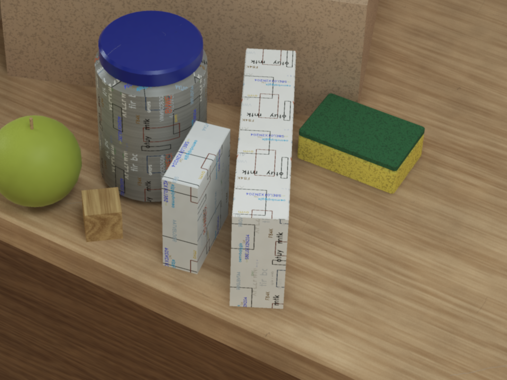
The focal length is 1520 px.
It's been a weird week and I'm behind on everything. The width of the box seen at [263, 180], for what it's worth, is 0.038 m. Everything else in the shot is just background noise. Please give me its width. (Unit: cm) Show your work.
Real span = 3.8 cm (as stated)
There's nothing to calculate: the width is 3.8 cm.
